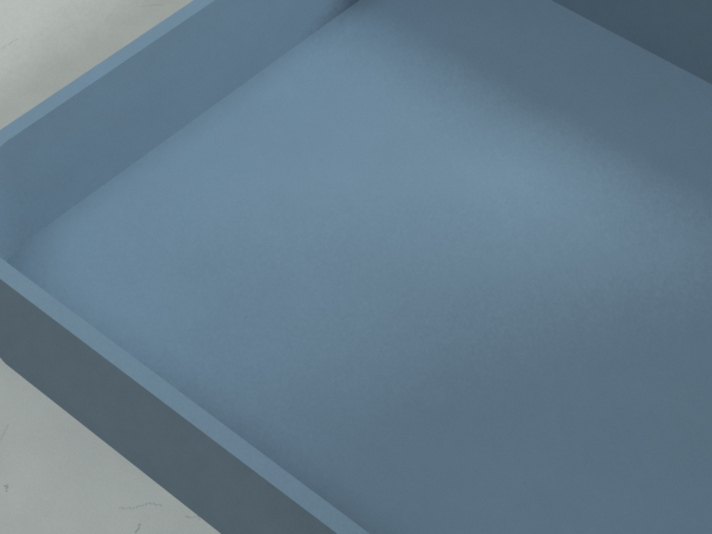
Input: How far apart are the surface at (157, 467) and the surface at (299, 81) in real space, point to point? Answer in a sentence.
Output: It comes to 8.1 inches.
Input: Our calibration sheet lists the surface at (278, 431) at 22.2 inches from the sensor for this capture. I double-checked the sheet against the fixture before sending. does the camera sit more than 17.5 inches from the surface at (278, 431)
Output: yep
